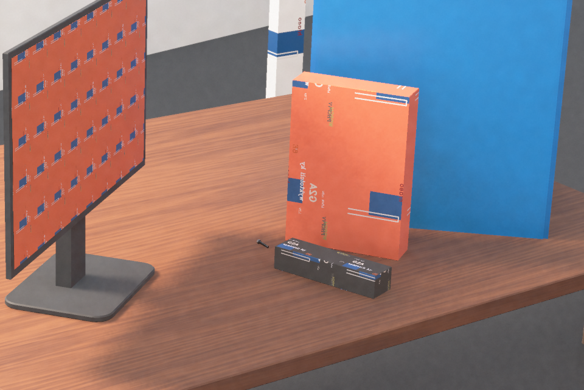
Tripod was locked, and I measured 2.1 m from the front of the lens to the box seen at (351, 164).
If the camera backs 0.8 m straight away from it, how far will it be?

It works out to 2.9 m.

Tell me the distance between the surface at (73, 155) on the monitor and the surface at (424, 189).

Straight line: 0.51 m.

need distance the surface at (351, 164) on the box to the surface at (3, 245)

Straight line: 0.44 m.

